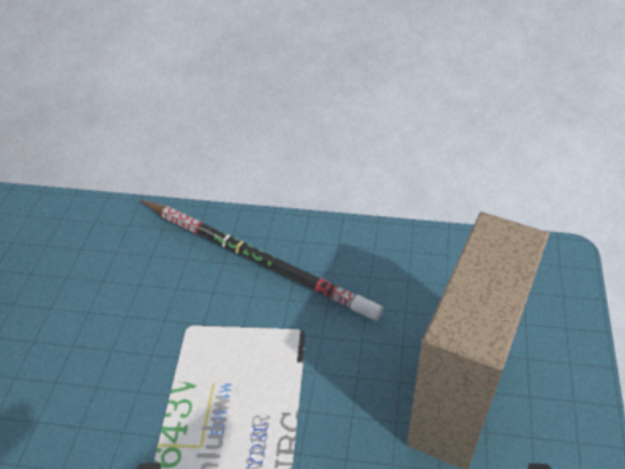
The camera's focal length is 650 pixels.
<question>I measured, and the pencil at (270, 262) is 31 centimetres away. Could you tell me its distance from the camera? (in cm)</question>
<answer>31 cm, as you mentioned.</answer>
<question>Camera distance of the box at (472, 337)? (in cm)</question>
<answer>Depth: 19.4 cm.</answer>
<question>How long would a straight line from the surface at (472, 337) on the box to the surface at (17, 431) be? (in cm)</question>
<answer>I get 18.7 cm.</answer>
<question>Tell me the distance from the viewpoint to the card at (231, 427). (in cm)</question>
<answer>That's 26.2 cm.</answer>
